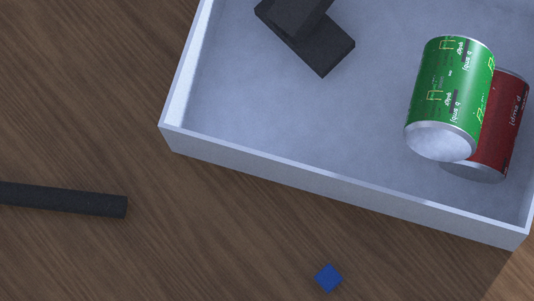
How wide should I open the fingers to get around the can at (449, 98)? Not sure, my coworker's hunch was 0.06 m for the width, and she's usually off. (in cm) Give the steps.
Distance ≈ 133.8 cm
Opposite edges: (413, 88), (485, 106)
Apparent size = √((485 - 413)² + (106 - 88)²) = 74 px
Focal length ≈ 1350 px
Actual size = distance · apparent size / focal length = 133.8 · 74 / 1350 = 7.3 cm
